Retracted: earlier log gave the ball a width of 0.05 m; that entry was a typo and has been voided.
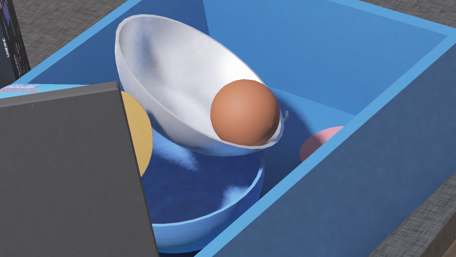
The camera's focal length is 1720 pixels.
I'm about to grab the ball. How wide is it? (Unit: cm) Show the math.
Distance from the camera ≈ 138.2 cm
Edge pixels: (211, 107), (279, 116)
Size in the image = √((279 − 211)² + (116 − 107)²) = 69 px
Physical size = distance from the camera × size in the image ÷ focal length = 138.2 × 69 ÷ 1720 = 5.5 cm
